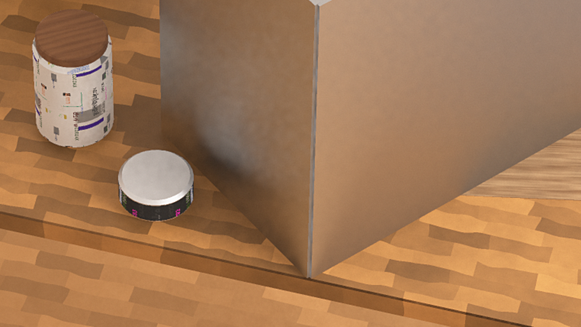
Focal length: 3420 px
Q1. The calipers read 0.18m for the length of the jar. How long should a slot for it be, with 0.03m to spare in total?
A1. 0.21m.

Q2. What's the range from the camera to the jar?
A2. 4.29m.

